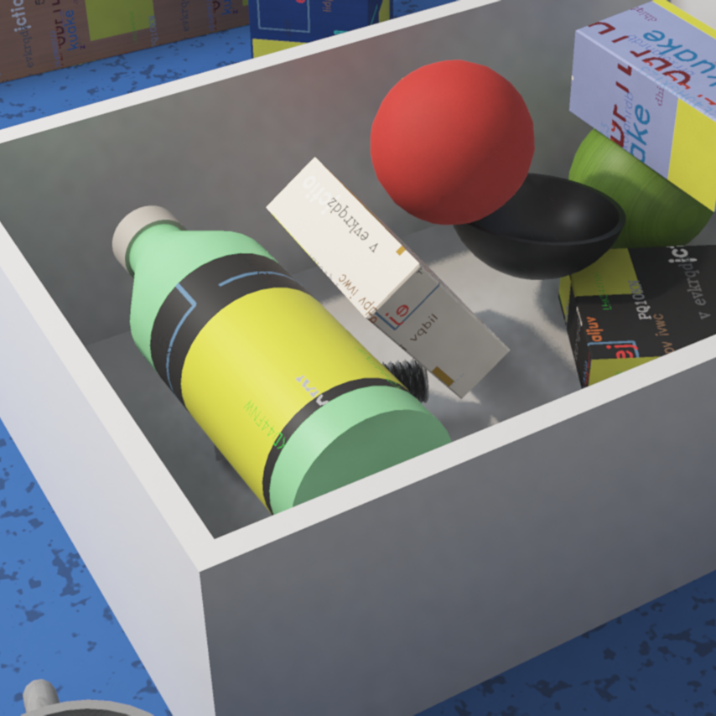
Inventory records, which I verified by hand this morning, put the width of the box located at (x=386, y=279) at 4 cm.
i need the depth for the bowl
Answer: Seen from the camera, the bowl lies at a depth of 97.4 cm.
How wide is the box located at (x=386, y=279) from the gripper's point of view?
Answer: The span of the box located at (x=386, y=279) from edge to edge is 4 cm.
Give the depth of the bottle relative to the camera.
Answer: The distance from the camera to the bottle is 71.1 cm.
